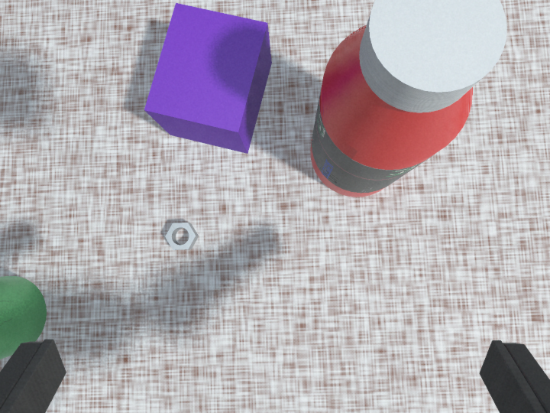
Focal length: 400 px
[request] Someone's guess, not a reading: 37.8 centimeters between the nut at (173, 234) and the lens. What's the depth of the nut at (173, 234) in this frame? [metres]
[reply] 0.194m
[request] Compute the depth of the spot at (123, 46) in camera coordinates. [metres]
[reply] 0.211m
